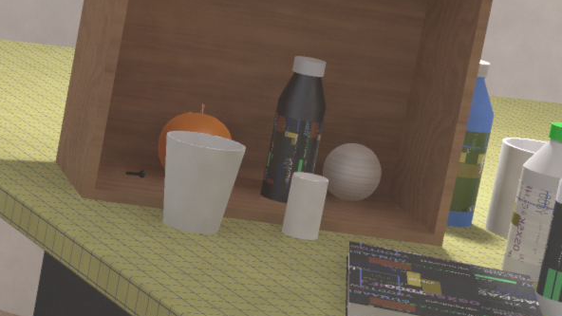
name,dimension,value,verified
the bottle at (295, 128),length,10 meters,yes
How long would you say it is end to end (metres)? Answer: That 10 meters doesn't fit this picture. I'd estimate 0.14 meters.
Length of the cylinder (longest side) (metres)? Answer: 0.06 meters
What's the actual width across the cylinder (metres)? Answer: 0.03 meters
